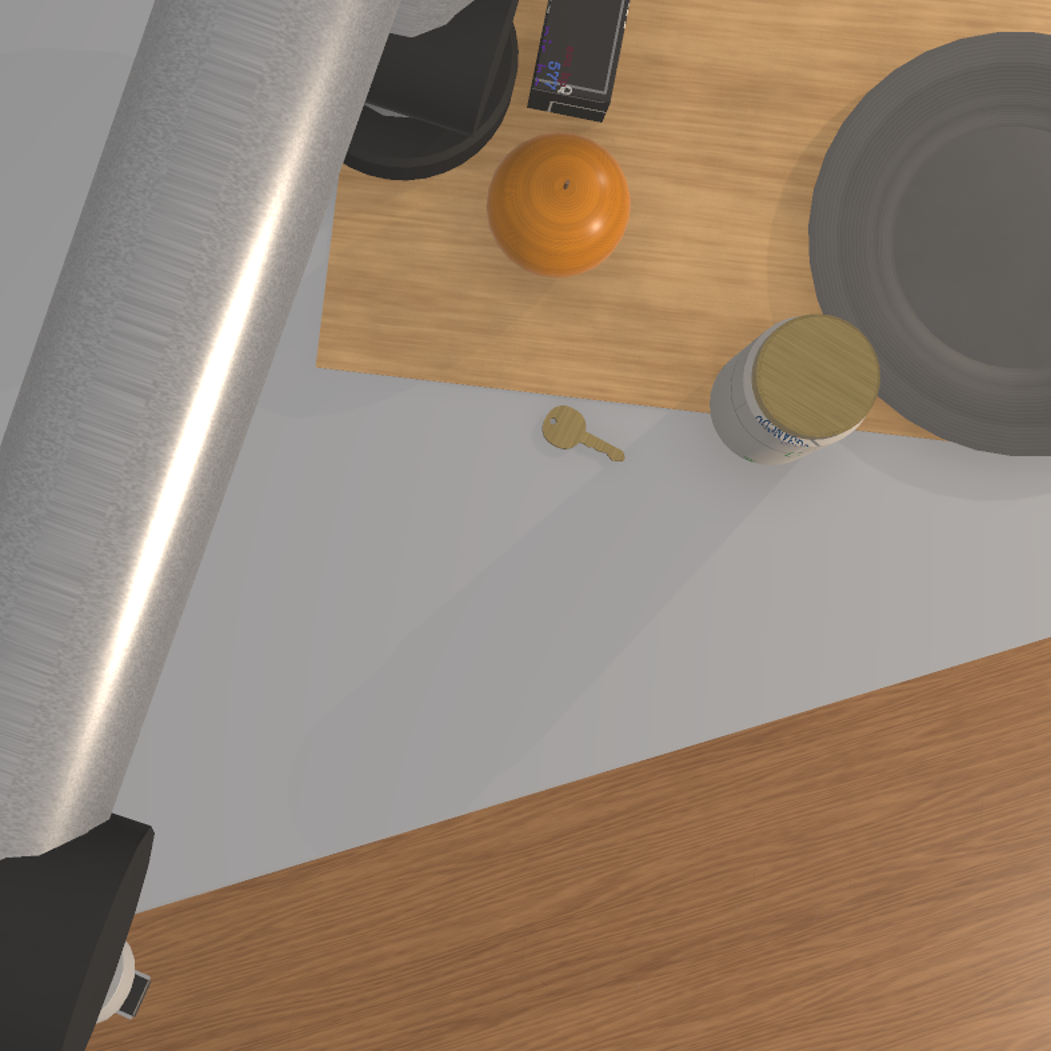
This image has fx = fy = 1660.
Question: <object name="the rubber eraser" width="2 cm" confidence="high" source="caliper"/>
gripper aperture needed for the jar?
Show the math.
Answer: Distance from the camera ≈ 86.5 cm
Edges: (759, 336), (830, 443)
Span in pixels = sqrt((830 - 759)^2 + (443 - 336)^2) = 128 px
True span = distance from the camera * span in pixels / focal length = 86.5 * 128 / 1660 = 6.7 cm
